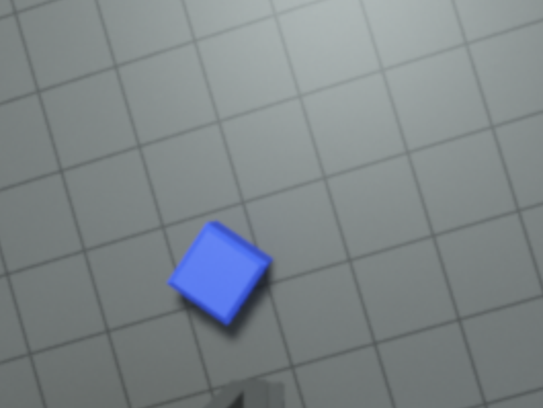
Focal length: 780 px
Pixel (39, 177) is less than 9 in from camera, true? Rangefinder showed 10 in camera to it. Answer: nope
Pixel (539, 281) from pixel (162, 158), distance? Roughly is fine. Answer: about 5 in
